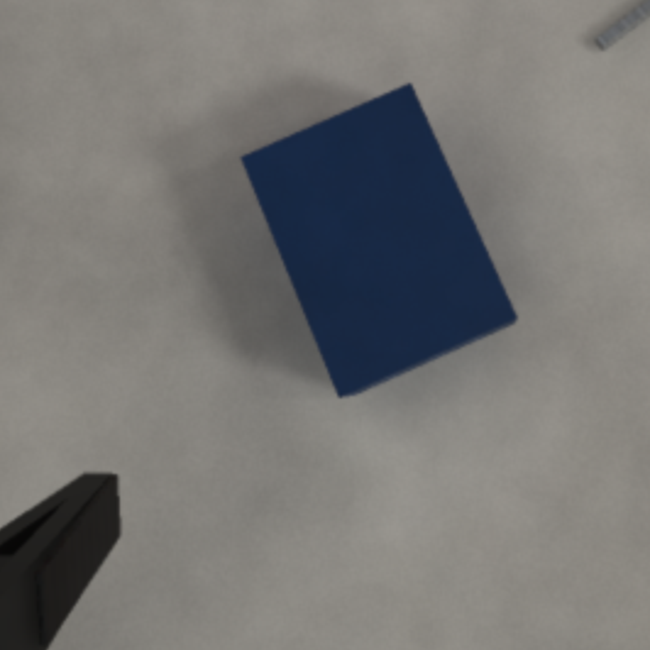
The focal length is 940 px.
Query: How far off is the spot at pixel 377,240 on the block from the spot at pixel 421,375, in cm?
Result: approx 4.1 centimetres
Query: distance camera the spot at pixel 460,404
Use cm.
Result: About 23.4 centimetres.
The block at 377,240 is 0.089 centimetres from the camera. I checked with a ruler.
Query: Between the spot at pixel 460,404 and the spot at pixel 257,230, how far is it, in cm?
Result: That's roughly 6.8 centimetres.
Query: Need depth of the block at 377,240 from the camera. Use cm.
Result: I think there's been a mix-up: it looks like 21.3 centimetres, not 0.089 centimetres.
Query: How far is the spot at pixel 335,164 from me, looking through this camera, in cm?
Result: Around 21.6 centimetres.
